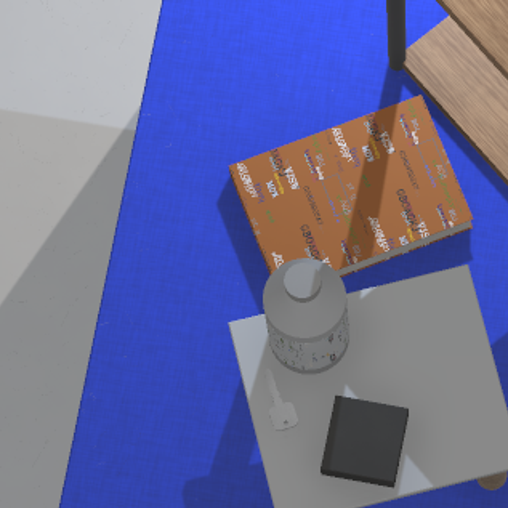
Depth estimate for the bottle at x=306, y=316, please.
Measured from the camera, the bottle at x=306, y=316 is 2.74 m away.
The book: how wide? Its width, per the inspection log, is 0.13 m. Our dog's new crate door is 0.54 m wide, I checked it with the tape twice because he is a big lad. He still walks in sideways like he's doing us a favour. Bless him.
Width-wise, the book comes in at 0.13 m.
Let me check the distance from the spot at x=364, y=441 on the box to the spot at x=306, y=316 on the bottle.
From the spot at x=364, y=441 on the box to the spot at x=306, y=316 on the bottle it is 0.14 m.
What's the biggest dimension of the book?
The span of the book along its longest direction is 0.19 m.
